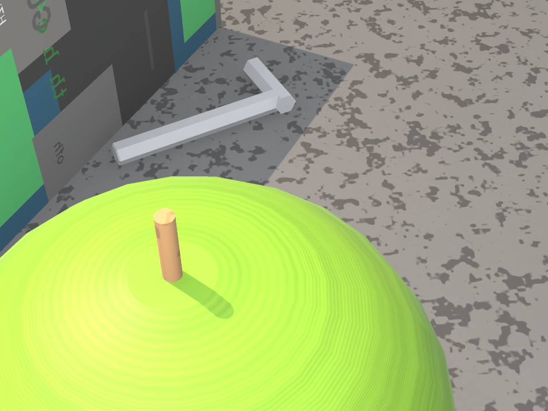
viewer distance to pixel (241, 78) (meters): 0.254
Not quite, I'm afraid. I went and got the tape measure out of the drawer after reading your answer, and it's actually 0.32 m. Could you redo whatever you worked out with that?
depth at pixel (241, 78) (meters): 0.32
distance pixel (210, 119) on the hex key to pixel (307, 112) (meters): 0.035
